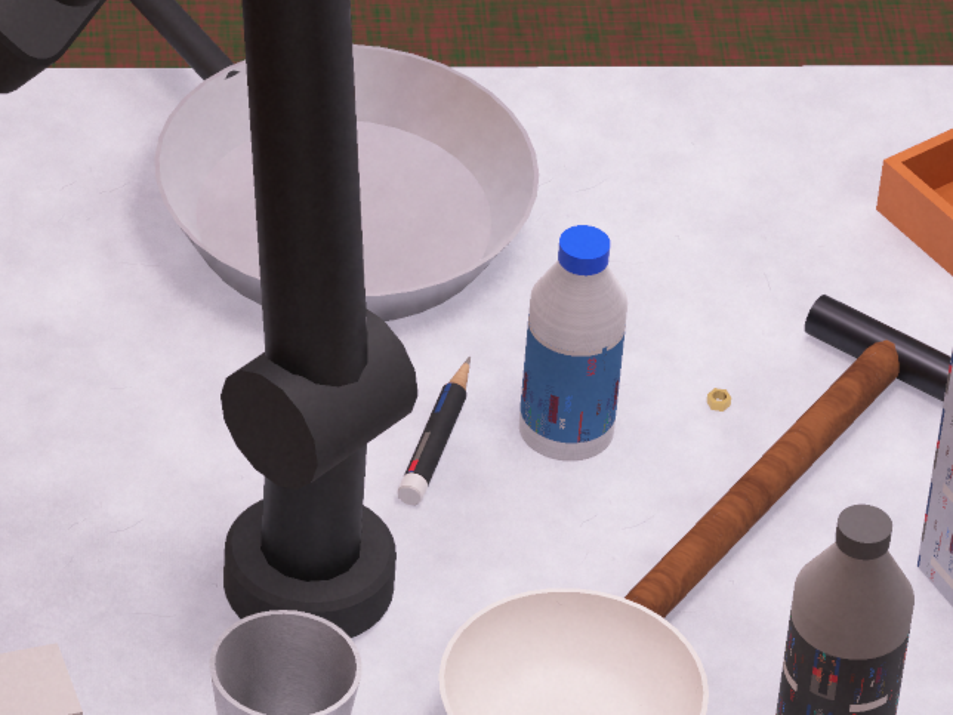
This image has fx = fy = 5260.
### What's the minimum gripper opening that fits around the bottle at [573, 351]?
Something like 0.06 m.

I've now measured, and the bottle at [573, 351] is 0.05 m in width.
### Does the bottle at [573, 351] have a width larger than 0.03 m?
Yes.

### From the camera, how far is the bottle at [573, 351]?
Depth: 2.78 m.

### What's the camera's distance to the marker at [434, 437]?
2.82 m from the camera.

